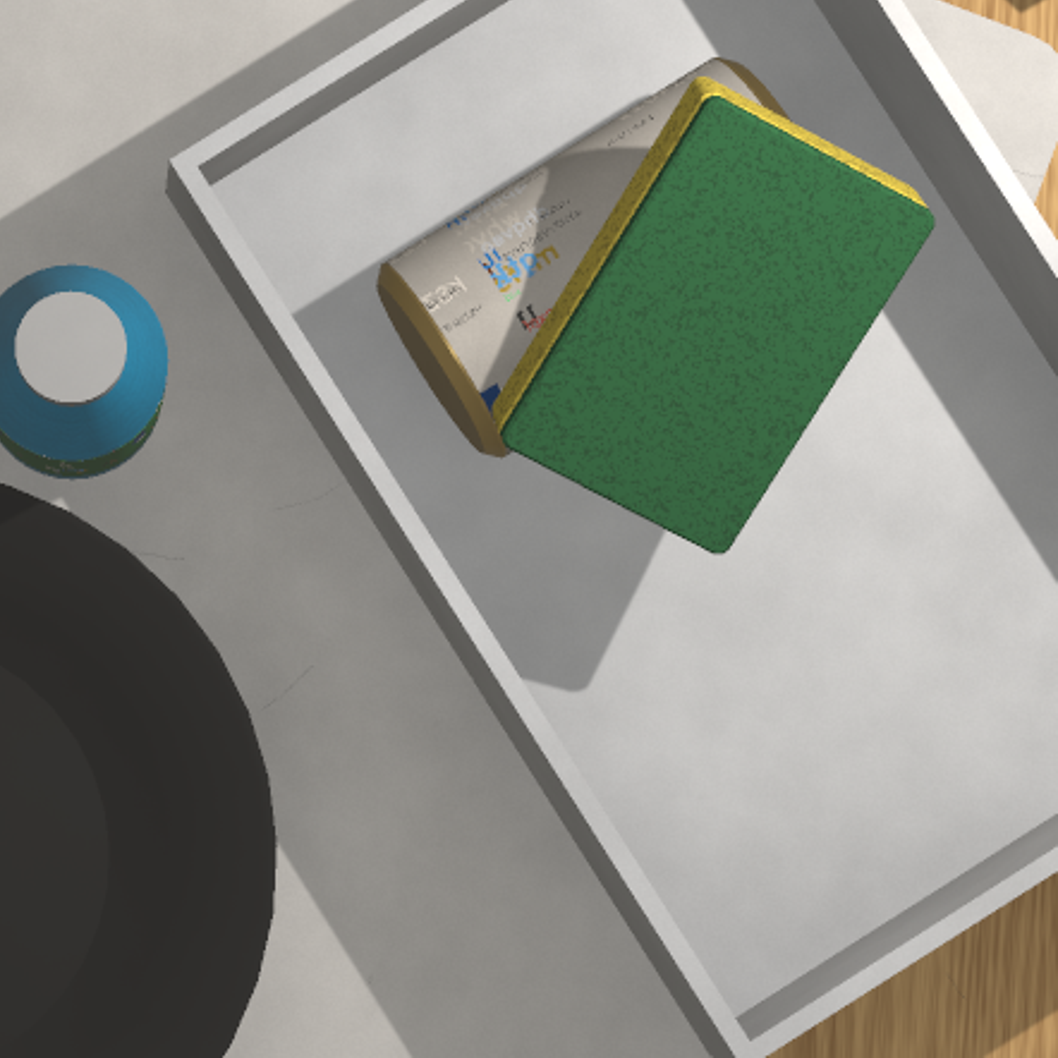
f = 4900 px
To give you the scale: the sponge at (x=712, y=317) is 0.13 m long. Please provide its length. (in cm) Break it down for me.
Physical span ~ 13.0 cm (as stated)
There's nothing to calculate: the length is 13.0 cm.
